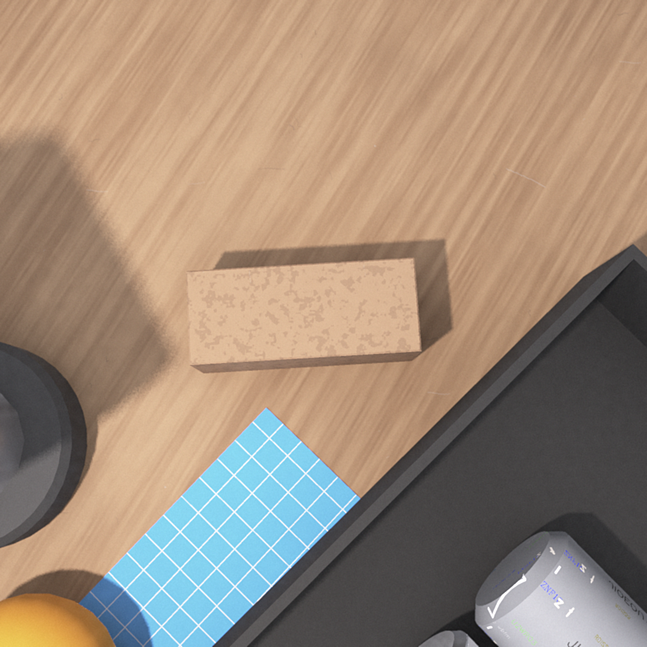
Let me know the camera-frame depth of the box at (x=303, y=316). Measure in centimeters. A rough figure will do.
41 cm
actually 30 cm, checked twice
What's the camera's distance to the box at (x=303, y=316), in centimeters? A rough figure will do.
30 cm
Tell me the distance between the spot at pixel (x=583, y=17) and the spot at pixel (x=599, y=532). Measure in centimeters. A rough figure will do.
21 cm
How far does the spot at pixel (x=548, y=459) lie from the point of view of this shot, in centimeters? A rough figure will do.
33 cm
